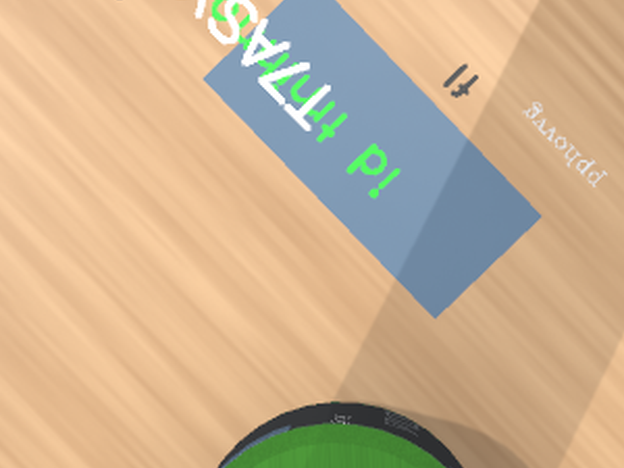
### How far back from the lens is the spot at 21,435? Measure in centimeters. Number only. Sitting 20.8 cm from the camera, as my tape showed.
20.8

